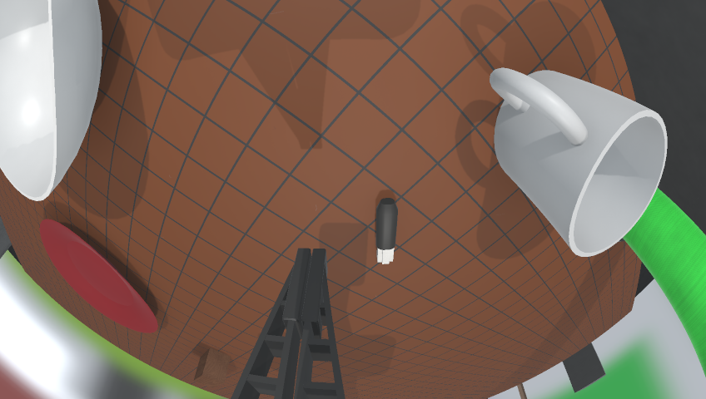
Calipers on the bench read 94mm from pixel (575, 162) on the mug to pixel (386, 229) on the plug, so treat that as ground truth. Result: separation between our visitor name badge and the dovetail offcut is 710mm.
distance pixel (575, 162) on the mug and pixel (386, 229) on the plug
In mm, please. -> 94mm
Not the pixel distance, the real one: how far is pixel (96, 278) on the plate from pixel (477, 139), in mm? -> Around 375mm
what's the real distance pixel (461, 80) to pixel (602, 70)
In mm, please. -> Around 98mm
